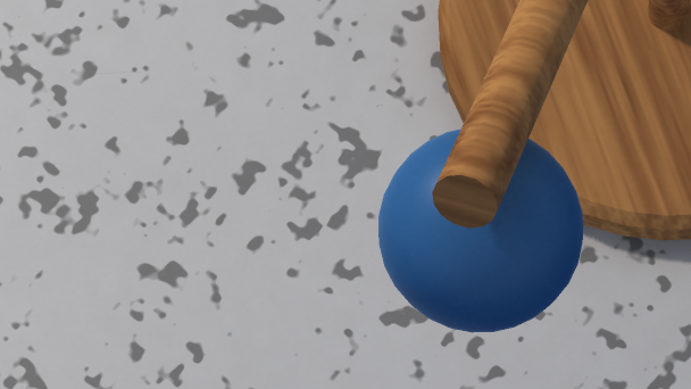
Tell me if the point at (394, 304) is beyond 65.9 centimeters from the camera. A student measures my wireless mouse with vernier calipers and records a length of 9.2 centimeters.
Yes
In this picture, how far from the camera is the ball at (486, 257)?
61.2 centimeters
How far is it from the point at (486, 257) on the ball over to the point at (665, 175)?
30.2 centimeters
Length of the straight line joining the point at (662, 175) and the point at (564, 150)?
2.8 centimeters
